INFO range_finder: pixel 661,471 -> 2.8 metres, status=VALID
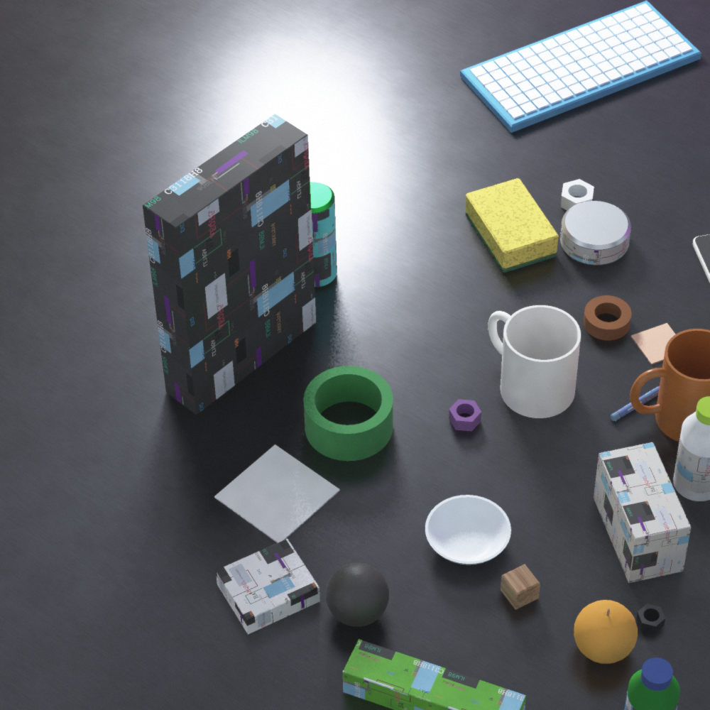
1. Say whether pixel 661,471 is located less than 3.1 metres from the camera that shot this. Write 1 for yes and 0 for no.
1
